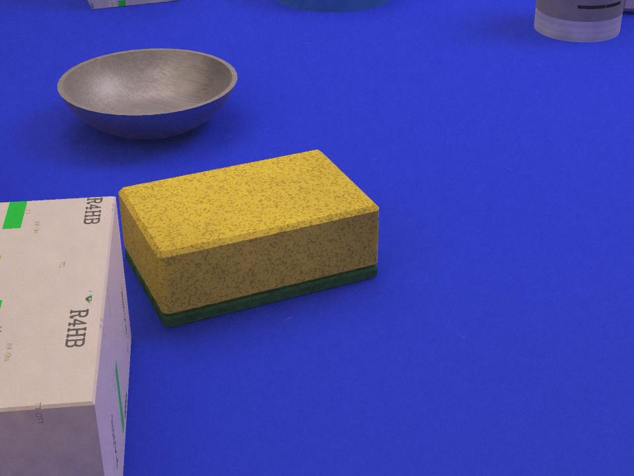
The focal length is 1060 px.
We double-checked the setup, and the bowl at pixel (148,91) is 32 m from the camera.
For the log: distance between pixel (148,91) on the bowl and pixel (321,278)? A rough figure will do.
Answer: 0.24 m
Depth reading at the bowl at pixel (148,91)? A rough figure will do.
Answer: It looks closer to 0.66 m, so I'd double-check that 32 m.
